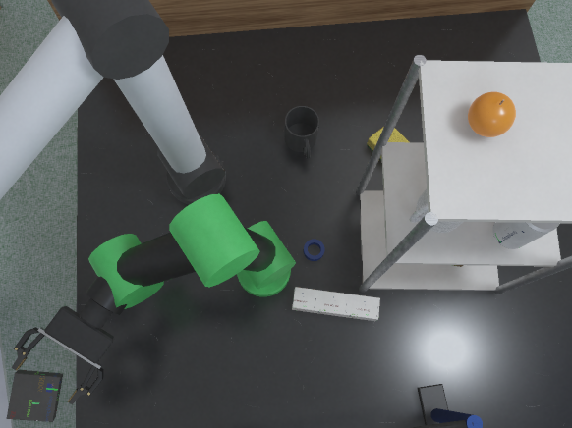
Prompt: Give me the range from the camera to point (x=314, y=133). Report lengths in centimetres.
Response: 123.7 centimeters.

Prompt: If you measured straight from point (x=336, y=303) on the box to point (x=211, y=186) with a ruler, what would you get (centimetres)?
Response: 39.6 centimeters.

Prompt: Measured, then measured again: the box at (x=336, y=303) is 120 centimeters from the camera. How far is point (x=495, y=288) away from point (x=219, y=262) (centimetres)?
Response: 79.2 centimeters.

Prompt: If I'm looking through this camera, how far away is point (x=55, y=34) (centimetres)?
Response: 69 centimeters.

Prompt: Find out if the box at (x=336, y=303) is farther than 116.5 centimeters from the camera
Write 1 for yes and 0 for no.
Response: 1

